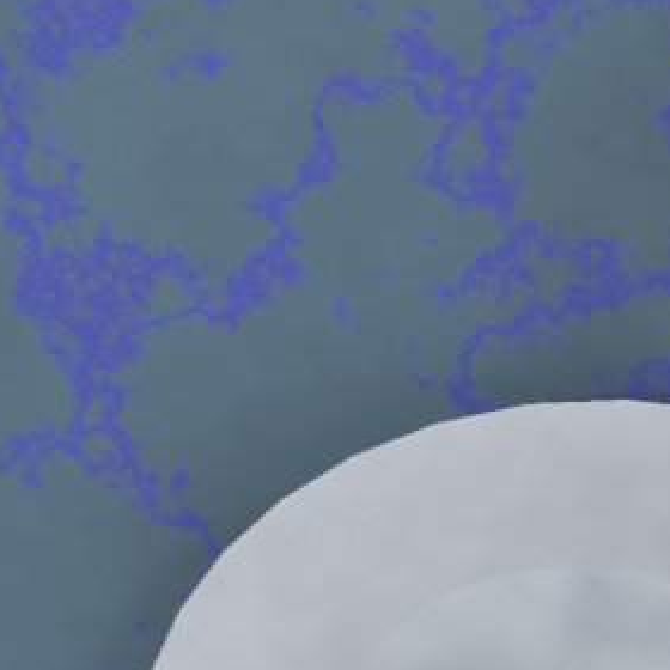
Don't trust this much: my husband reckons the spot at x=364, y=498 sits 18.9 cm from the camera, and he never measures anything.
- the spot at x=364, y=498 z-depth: 20.9 cm
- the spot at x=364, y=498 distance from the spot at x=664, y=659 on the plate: 10 cm
